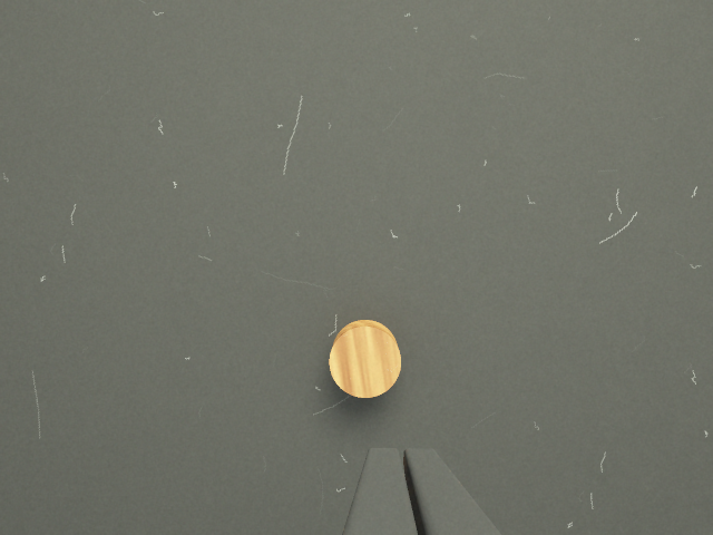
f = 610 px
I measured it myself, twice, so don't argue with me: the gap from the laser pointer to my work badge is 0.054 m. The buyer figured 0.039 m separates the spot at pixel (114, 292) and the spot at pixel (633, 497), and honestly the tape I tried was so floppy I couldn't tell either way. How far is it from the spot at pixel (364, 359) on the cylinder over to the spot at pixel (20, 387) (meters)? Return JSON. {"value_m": 0.19}
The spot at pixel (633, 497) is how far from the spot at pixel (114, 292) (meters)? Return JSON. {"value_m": 0.302}
